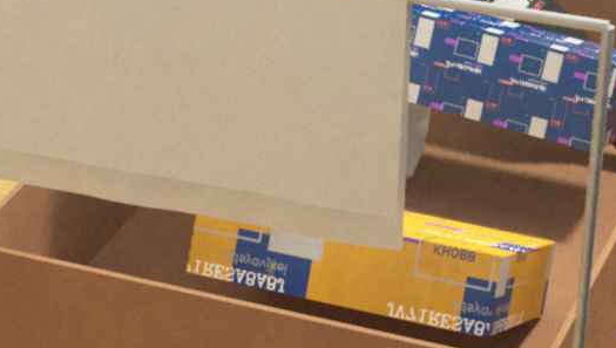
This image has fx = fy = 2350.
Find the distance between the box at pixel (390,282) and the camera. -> Approximately 1.55 m
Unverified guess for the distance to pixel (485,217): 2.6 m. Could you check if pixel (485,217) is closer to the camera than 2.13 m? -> Yes
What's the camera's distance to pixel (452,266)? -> Approximately 1.54 m
